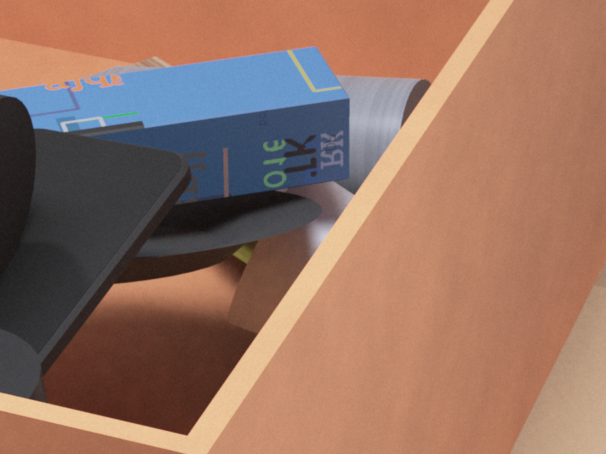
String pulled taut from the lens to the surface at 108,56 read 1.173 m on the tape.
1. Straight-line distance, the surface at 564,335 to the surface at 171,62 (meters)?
0.265 m
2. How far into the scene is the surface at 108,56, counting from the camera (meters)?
1.173 m
